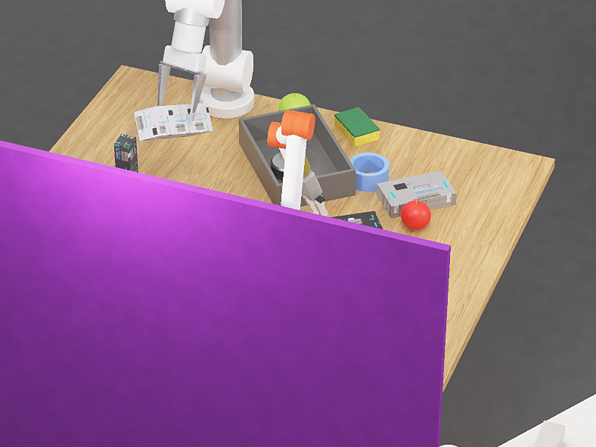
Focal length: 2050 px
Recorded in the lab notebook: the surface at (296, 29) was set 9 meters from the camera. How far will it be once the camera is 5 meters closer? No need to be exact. That would be 4 meters.
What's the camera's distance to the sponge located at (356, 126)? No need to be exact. The depth is 6.6 meters.
